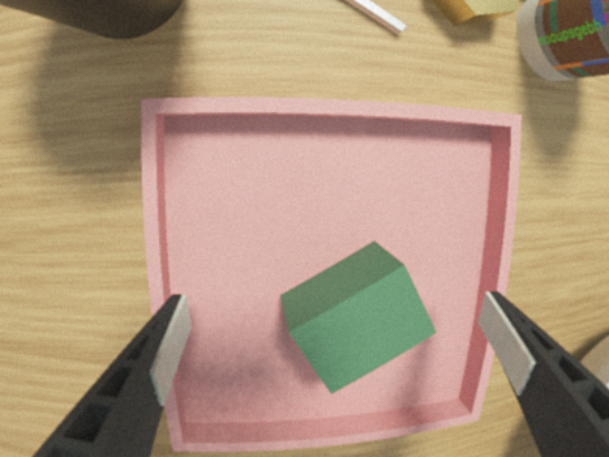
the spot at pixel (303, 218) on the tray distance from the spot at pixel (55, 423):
170 mm
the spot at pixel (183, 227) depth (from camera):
160 mm
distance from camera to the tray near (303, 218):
166 mm
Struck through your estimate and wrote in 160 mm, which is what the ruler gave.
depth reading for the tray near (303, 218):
160 mm
